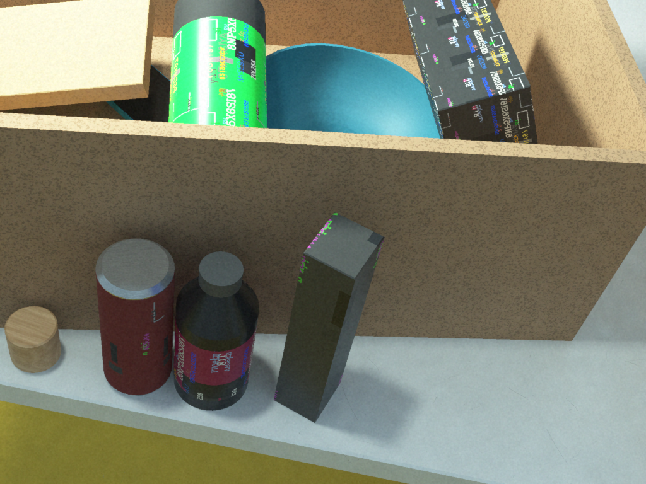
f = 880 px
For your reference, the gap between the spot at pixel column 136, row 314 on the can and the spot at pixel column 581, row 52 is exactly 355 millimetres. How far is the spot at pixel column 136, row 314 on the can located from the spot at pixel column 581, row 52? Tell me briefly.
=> 355 millimetres, as you mentioned.
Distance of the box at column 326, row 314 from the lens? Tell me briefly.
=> That's 482 millimetres.
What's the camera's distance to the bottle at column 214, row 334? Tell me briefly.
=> Depth: 499 millimetres.
